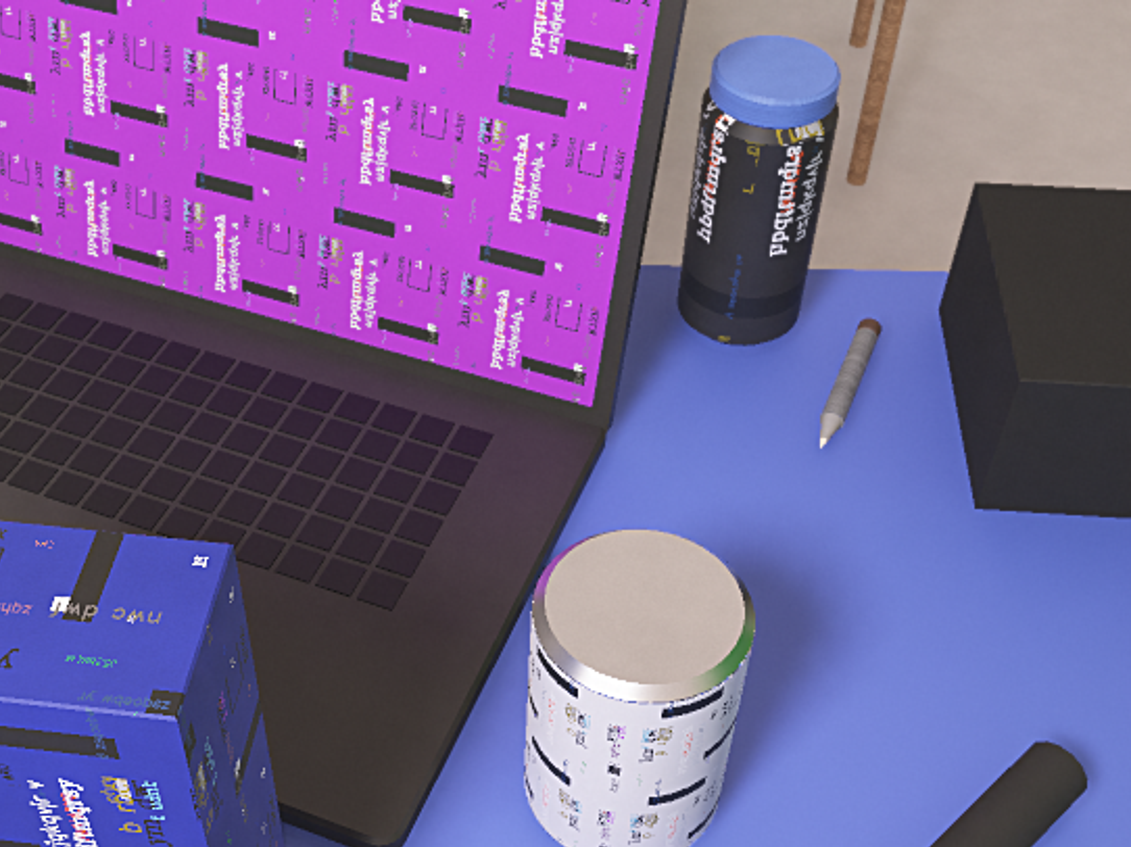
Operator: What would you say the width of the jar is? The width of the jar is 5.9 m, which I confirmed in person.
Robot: I think there's been a mix-up: it looks like 5.9 centimeters, not 5.9 m.
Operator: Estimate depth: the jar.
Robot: 68.9 centimeters
